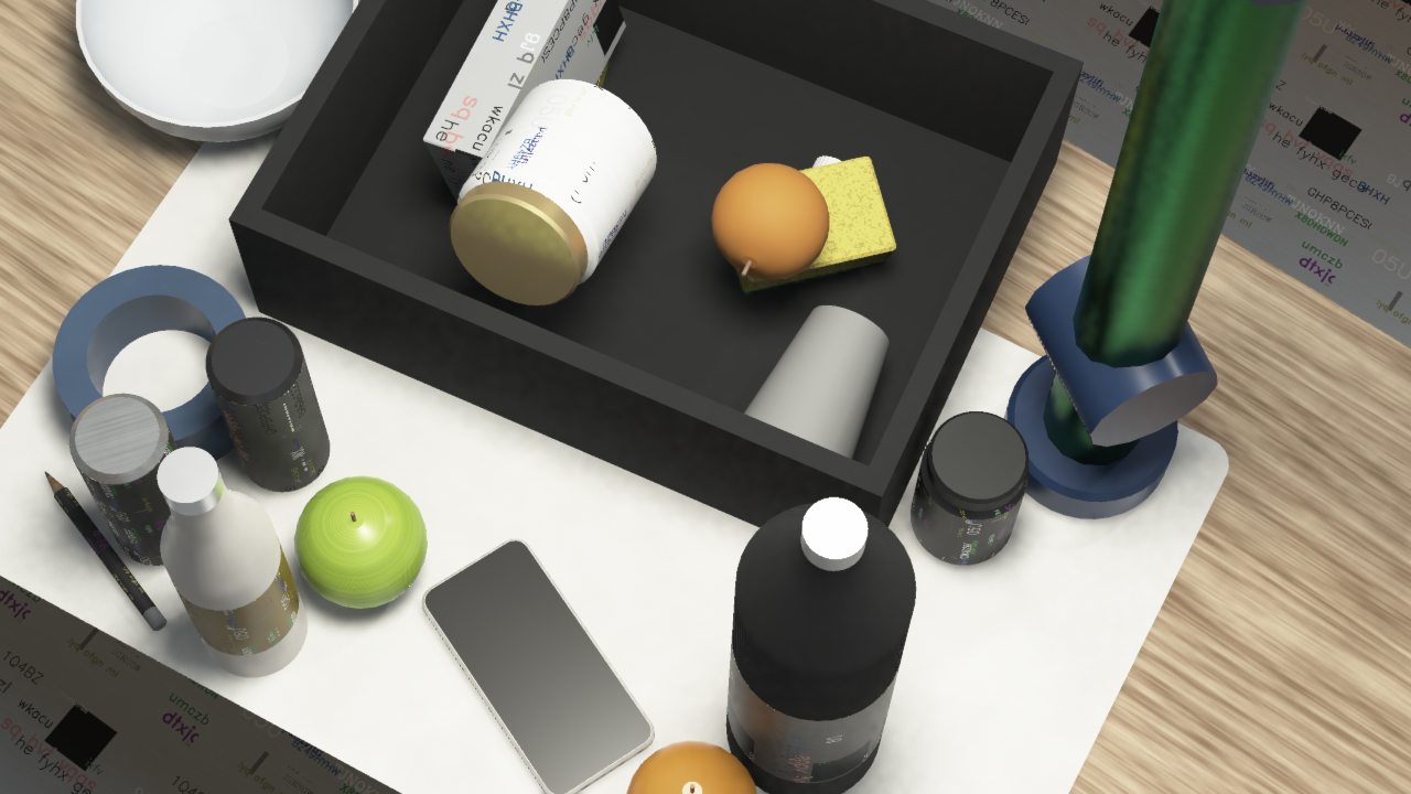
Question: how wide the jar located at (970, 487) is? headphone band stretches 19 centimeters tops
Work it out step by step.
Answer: Distance: about 145.9 cm
Opposite edges: (918, 472), (1021, 503)
Apparent span = sqrt((1021 - 918)^2 + (503 - 472)^2) = 108 px
Focal length: about 2620 px
Real span = distance * apparent span / focal length = 145.9 * 108 / 2620 = 6.0 cm
